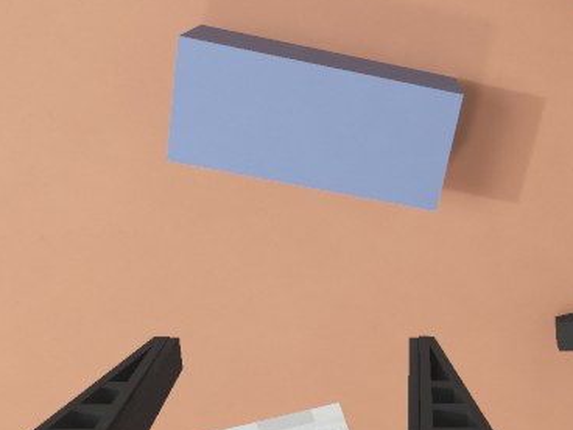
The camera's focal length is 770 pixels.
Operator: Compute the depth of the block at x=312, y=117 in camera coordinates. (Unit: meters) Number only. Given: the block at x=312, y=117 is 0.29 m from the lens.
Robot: 0.29
